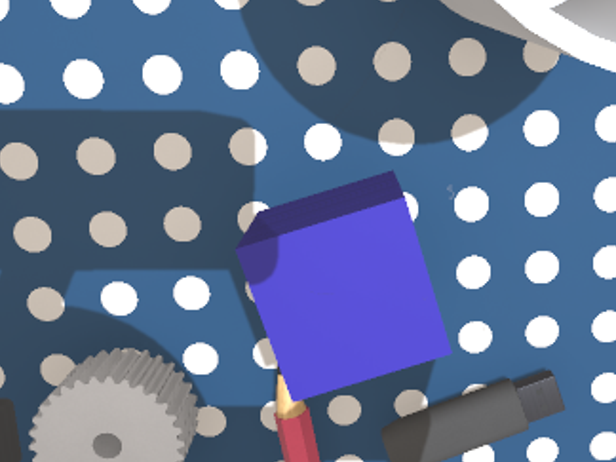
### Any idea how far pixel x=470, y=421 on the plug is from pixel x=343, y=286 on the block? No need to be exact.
7 centimetres

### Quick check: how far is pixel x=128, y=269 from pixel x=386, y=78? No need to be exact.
9 centimetres

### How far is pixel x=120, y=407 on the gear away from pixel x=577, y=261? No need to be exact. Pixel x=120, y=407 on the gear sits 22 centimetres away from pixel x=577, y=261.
22 centimetres

